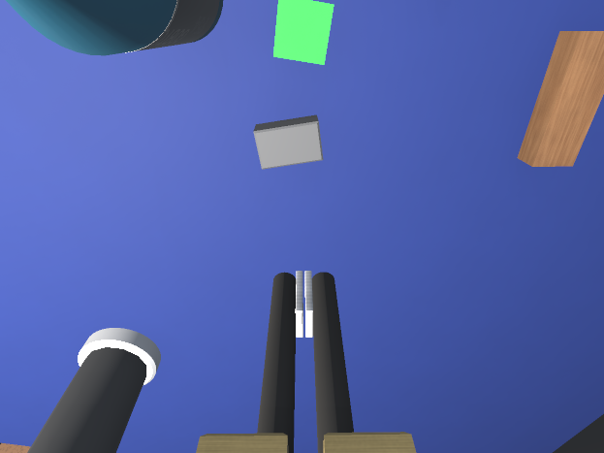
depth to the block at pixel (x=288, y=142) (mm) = 268
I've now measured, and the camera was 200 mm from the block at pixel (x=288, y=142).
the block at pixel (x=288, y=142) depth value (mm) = 200
